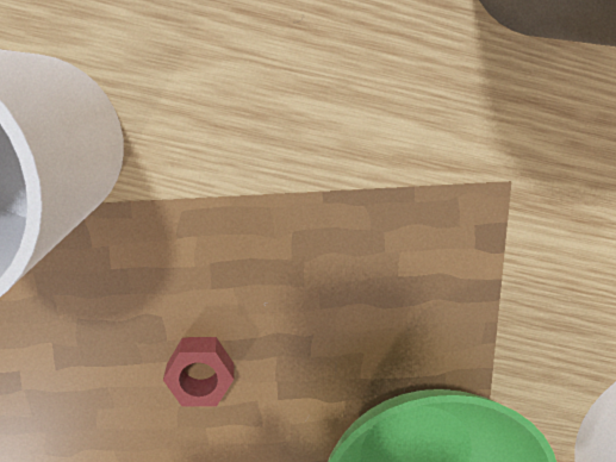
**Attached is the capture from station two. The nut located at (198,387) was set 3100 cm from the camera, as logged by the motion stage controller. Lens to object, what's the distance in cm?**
3100 cm can't be right. It looks like about 22.3 cm.

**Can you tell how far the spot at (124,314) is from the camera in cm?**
about 21.6 cm

